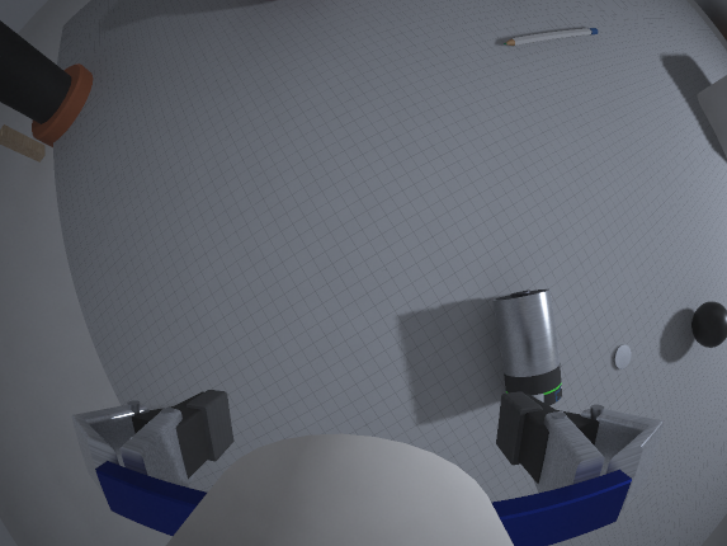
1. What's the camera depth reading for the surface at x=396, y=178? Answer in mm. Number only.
182
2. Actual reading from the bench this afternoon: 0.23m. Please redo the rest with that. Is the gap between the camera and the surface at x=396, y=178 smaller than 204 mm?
No.
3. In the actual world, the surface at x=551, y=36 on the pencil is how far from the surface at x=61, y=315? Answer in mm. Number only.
2148
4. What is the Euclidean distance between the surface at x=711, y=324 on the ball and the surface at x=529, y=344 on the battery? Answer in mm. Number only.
240
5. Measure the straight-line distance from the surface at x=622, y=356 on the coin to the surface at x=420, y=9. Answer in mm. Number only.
392
